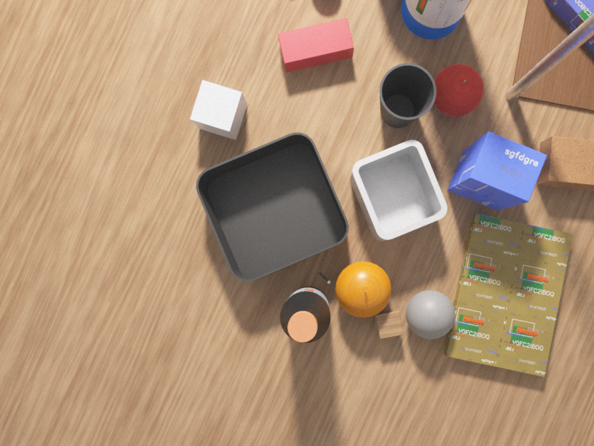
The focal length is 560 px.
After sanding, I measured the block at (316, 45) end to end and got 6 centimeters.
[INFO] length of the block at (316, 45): 6 centimeters.
